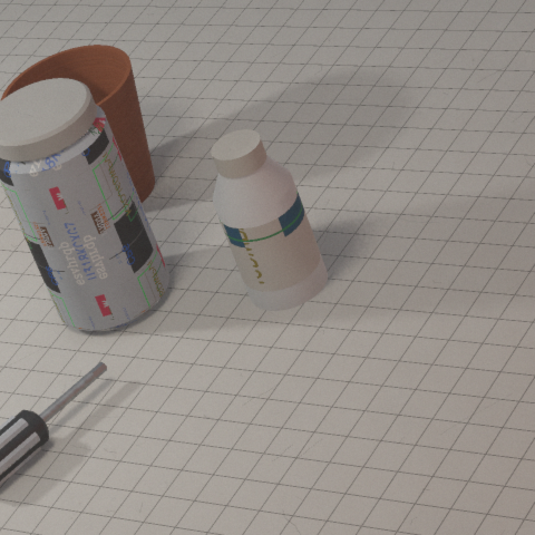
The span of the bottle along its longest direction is 0.11 m.
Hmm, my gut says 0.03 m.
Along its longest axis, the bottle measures 0.11 m.
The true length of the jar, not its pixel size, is 0.16 m.
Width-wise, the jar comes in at 0.07 m.
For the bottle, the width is 0.05 m.
